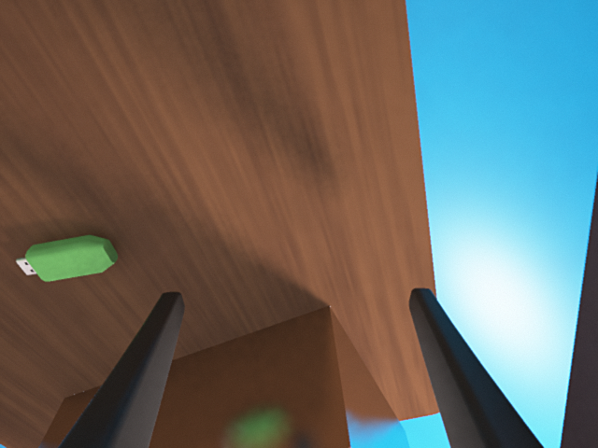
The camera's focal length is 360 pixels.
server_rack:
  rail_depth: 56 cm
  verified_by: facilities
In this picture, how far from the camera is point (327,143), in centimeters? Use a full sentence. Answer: Measured from the camera, point (327,143) is 11.9 cm away.
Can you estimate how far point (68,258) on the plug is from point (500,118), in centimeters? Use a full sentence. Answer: The Euclidean distance from point (68,258) on the plug to point (500,118) measures 15.8 cm.
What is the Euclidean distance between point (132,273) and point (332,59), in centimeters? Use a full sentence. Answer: As the crow flies, point (132,273) to point (332,59) is 11.2 cm.
